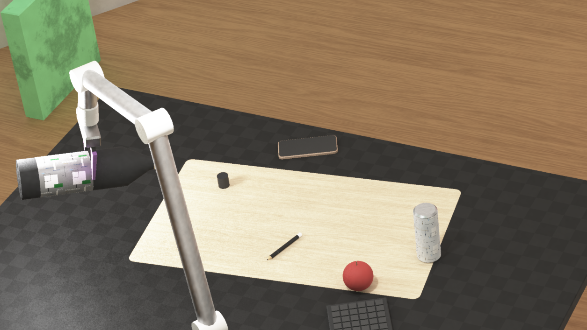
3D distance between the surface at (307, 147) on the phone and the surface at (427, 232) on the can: 1.8 ft
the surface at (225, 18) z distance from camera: 20.7 ft
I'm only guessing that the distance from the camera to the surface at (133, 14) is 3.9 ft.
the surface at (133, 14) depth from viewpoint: 21 ft
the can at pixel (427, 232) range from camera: 12.7 ft
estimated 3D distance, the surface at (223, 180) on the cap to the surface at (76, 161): 1.5 ft
